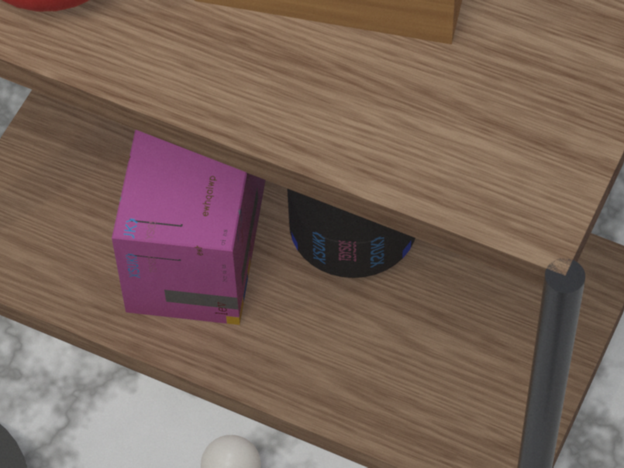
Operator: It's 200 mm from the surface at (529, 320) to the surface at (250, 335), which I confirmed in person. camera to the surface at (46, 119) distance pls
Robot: approx. 1637 mm
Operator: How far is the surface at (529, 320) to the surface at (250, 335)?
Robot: 200 mm
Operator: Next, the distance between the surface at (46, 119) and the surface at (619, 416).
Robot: approx. 485 mm
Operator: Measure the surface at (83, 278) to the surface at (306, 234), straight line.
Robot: approx. 169 mm
